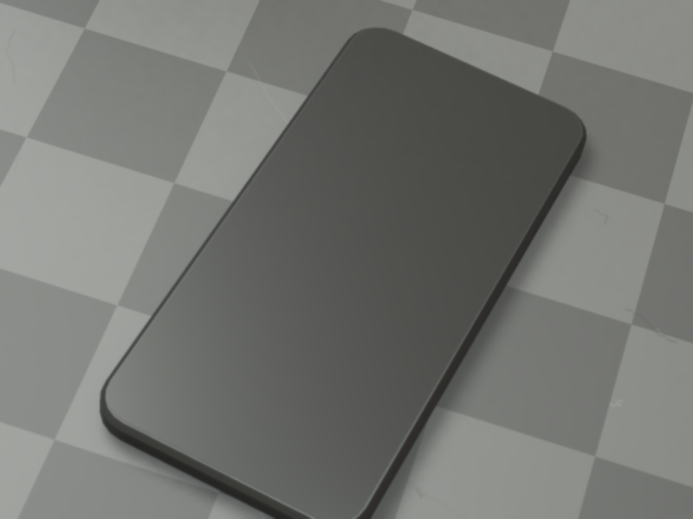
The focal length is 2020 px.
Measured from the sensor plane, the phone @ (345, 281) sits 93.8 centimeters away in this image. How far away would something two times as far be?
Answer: That would be 187.6 centimeters.
